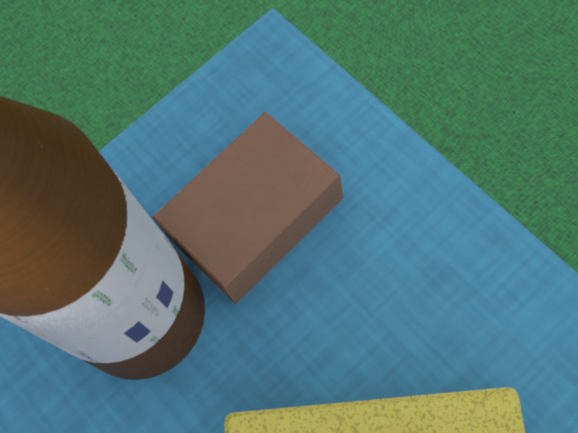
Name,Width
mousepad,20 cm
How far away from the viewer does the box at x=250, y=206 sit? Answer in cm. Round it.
34 cm

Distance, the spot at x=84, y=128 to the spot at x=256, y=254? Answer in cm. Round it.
95 cm

